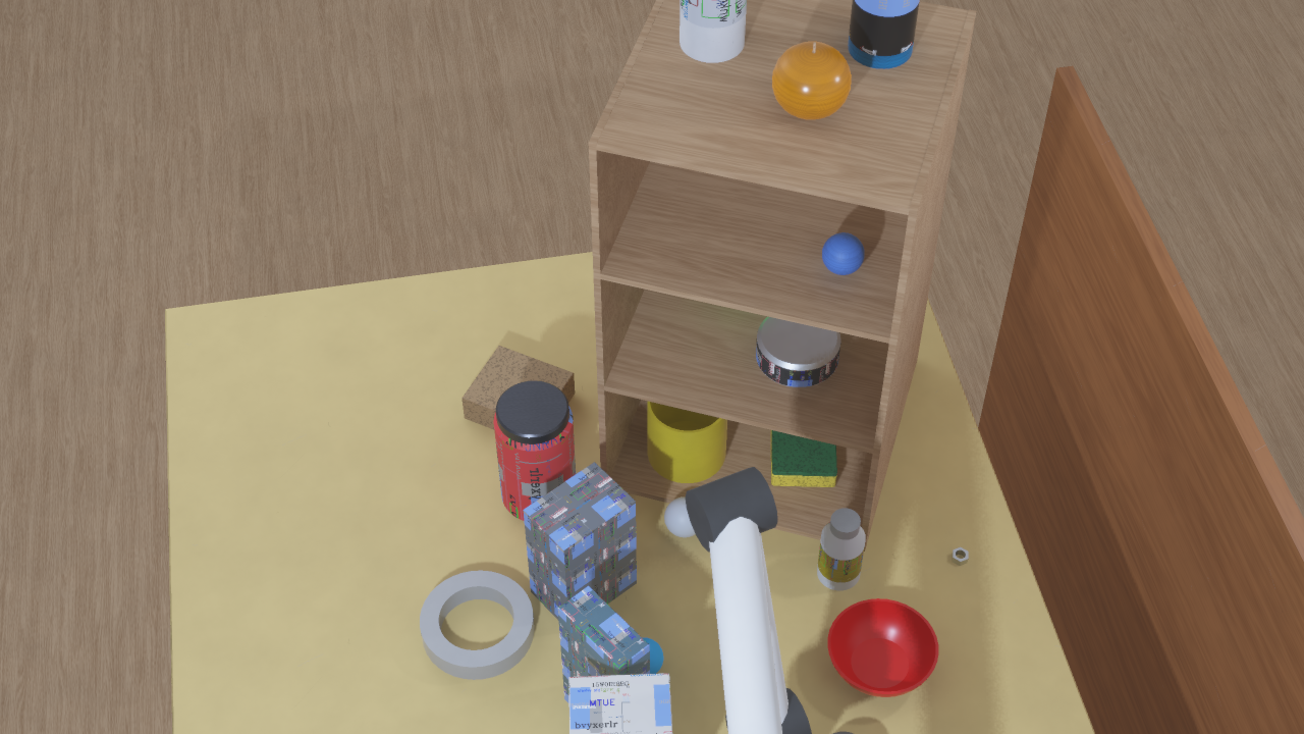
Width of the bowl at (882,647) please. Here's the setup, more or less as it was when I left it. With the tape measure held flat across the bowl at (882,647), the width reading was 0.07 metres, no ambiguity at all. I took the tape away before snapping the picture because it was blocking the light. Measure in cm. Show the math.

Actual size ≈ 7.0 cm (as stated)
Answer: 7.0 cm
